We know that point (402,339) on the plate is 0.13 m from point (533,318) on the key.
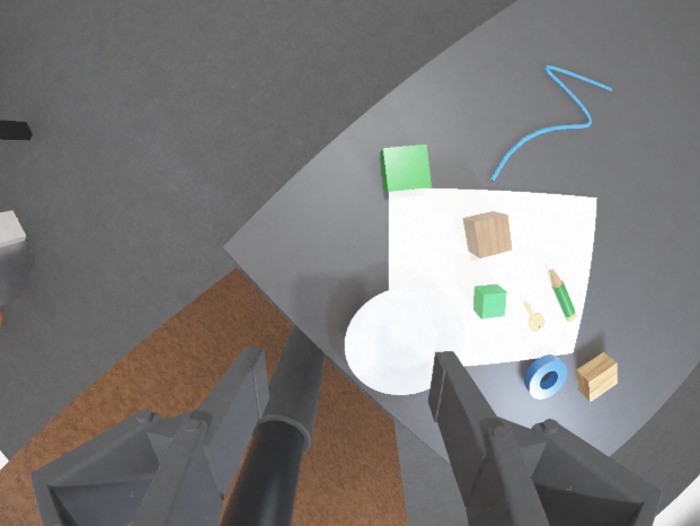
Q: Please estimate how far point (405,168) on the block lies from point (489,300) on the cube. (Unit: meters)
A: The distance from point (405,168) on the block to point (489,300) on the cube is 0.127 m.
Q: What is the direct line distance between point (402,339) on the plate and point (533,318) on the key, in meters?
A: Measured point to point, point (402,339) on the plate and point (533,318) on the key are 0.13 m apart.
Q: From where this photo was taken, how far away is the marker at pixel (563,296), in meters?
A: The z-distance from the camera to the marker at pixel (563,296) is 0.261 m.
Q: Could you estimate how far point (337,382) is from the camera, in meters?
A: The distance from the camera to point (337,382) is 0.782 m.
